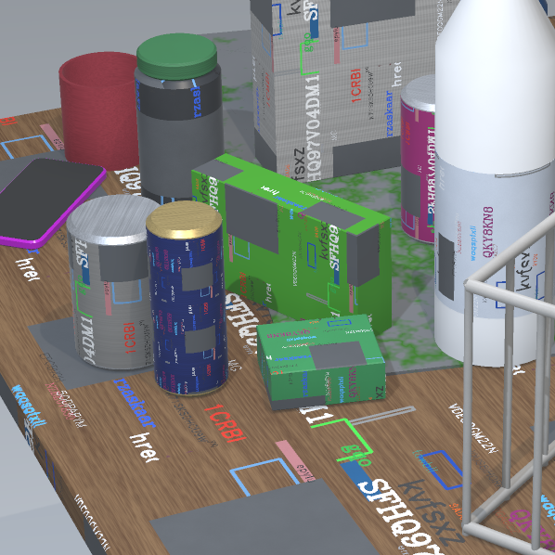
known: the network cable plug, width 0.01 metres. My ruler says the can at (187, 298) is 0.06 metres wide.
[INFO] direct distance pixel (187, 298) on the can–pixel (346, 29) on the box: 0.43 metres
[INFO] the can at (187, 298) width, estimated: 0.06 metres
